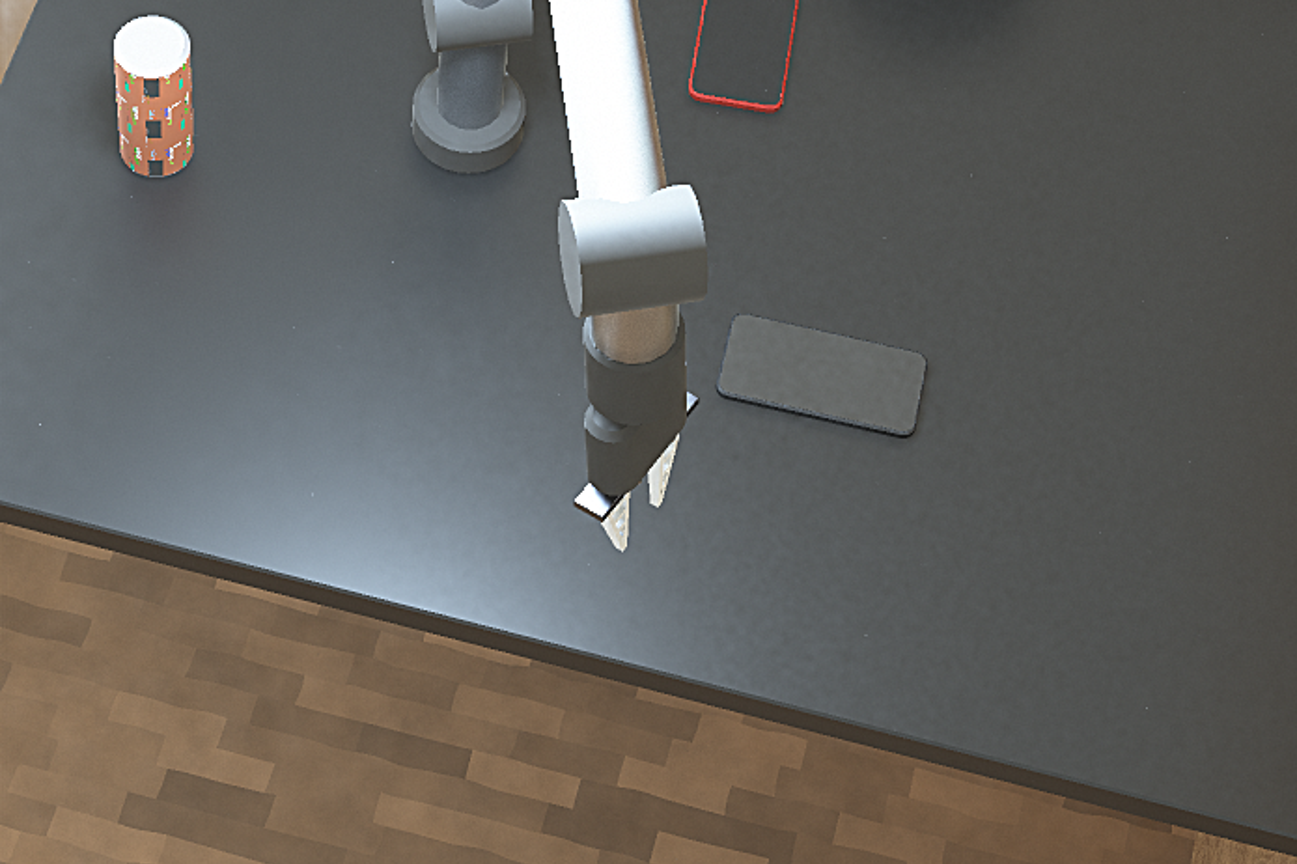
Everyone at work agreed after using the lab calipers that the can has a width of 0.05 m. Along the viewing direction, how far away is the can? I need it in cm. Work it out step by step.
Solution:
Real size = 5.0 cm (your figure)
Opposite edges: (117, 98), (190, 95)
Apparent size = sqrt((190 - 117)^2 + (98 - 95)^2) = 73 px
Focal length ≈ 3570 px
Distance from the camera = focal length * real size / apparent size = 3570 * 5.0 / 73 = 244.5 cm
